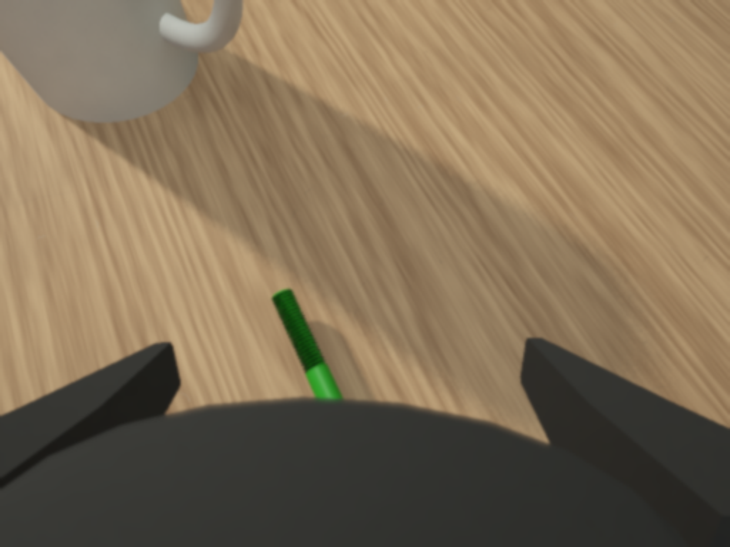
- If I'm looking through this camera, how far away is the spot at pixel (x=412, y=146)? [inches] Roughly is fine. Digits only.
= 7
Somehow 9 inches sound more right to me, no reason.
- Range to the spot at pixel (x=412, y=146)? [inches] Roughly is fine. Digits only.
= 7
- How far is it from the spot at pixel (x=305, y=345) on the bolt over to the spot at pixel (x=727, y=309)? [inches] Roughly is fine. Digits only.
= 6
